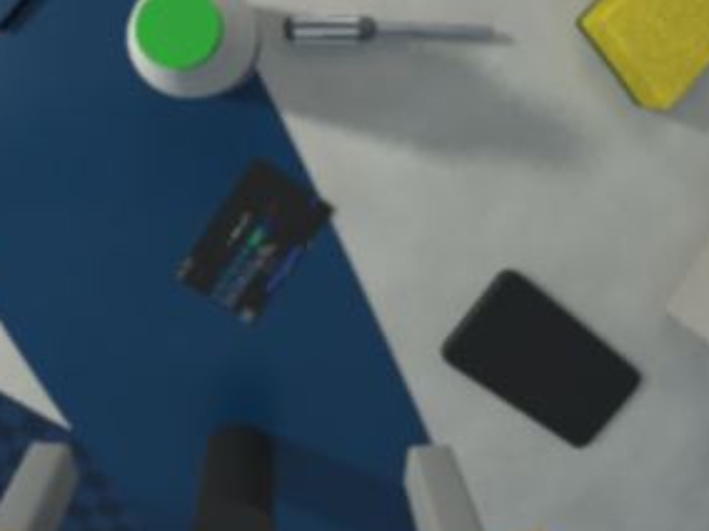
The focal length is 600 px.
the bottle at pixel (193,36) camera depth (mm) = 189
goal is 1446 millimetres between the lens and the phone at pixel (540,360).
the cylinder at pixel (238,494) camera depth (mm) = 304
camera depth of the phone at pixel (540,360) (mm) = 377
